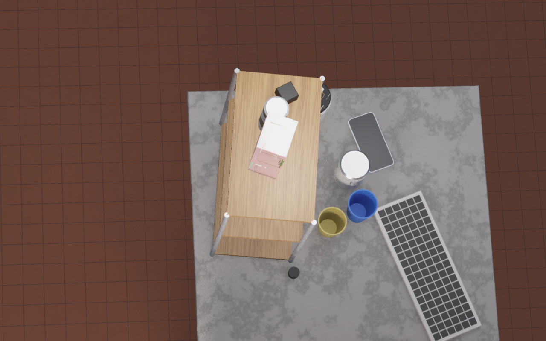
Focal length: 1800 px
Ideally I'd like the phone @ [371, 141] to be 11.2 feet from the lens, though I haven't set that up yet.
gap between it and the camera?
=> 14.4 feet
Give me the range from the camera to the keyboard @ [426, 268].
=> 14.2 feet
